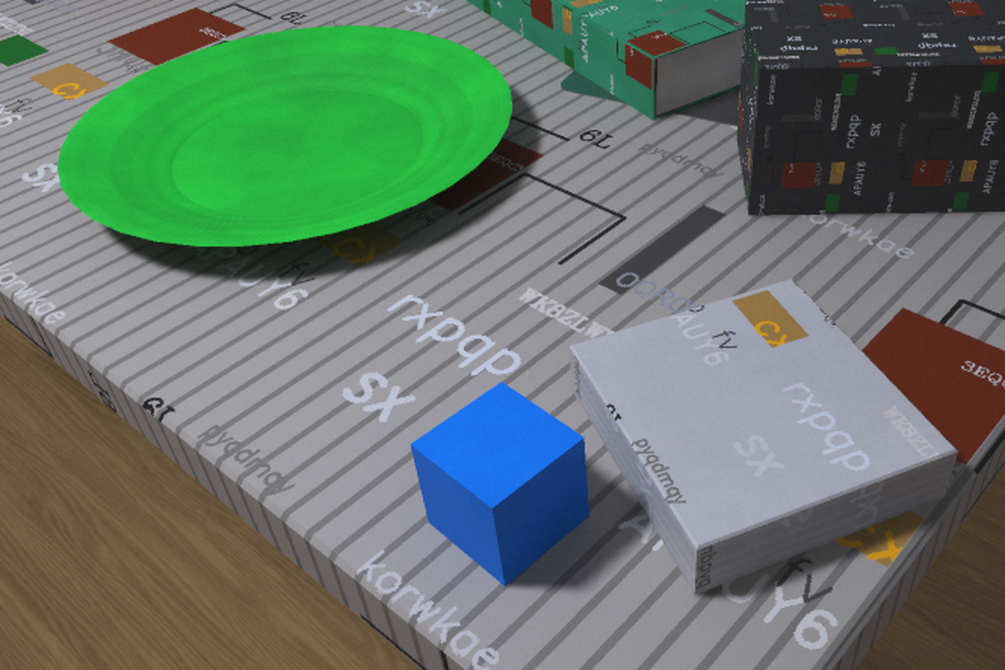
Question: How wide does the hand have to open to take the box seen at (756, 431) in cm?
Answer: I'd say 9.2 cm.

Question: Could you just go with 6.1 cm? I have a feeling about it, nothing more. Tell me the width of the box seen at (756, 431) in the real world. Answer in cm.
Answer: roughly 9.2 cm

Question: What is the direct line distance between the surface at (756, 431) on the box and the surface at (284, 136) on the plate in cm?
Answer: They're about 31.1 cm apart.

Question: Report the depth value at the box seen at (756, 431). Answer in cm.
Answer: Its depth is about 31.3 cm.

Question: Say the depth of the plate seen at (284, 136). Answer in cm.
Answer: I'd say 50.1 cm.

